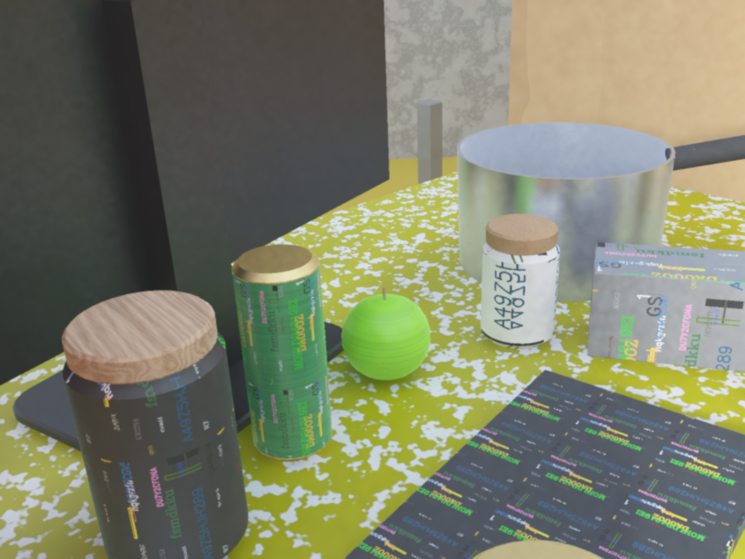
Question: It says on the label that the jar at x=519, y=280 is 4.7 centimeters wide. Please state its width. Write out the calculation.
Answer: True span ≈ 4.7 cm (your figure)
So the width is 4.7 cm.
